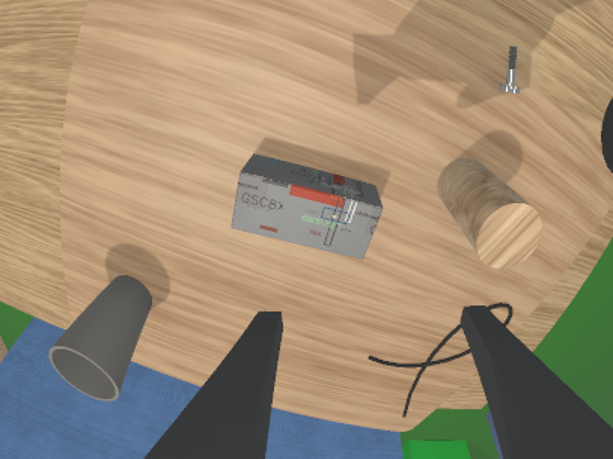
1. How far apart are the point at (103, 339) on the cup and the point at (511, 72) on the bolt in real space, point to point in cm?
34
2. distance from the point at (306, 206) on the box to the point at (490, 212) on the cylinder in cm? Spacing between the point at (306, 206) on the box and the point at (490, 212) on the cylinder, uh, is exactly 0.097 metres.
9.7
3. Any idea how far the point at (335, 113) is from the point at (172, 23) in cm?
11.9
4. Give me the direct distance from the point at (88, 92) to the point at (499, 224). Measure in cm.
27
